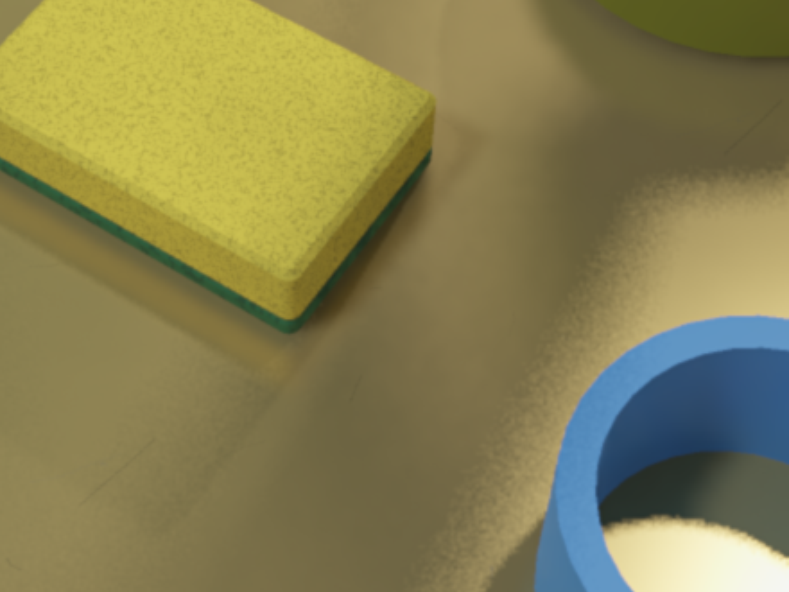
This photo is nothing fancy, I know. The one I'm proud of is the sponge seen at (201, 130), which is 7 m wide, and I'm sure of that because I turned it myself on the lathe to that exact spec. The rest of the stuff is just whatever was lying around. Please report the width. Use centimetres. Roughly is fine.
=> About 7 centimetres, going by the photo. Is 7 m a typo?
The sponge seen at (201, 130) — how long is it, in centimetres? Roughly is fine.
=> 11 centimetres
